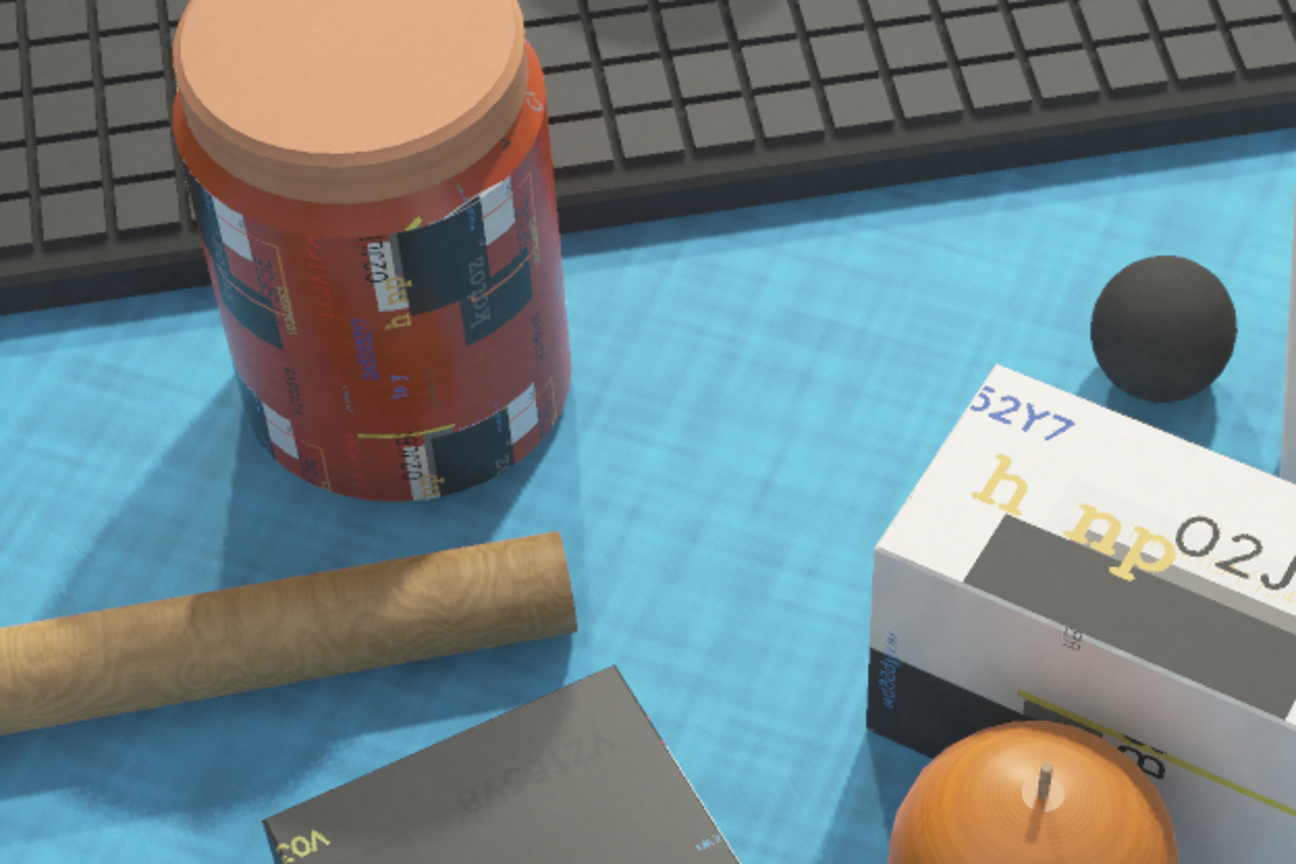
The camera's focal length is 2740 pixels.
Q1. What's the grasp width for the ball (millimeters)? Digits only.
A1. 36

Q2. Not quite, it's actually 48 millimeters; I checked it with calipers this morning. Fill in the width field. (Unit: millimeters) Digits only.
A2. 48

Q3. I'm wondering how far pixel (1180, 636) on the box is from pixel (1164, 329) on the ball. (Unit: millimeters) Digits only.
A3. 170

